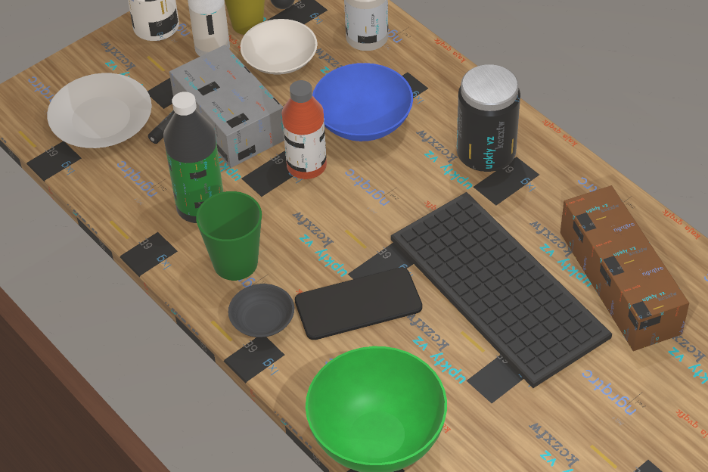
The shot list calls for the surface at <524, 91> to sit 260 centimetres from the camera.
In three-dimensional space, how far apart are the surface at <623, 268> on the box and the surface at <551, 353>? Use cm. 14 cm.
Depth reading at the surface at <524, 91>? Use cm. 318 cm.
